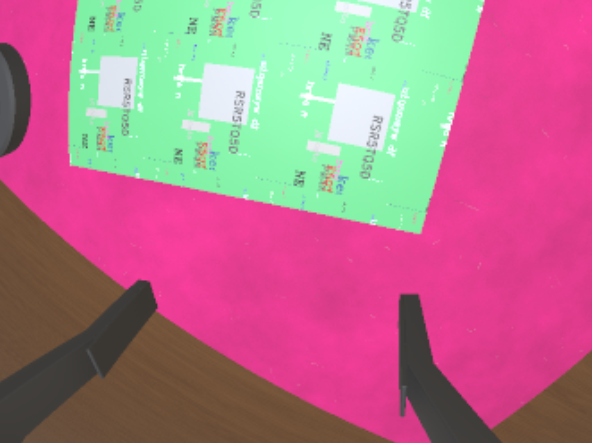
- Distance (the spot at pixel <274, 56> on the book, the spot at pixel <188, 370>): 1.661 m
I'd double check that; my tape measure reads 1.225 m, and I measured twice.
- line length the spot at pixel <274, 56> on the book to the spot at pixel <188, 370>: 1.225 m
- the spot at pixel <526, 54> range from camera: 0.126 m
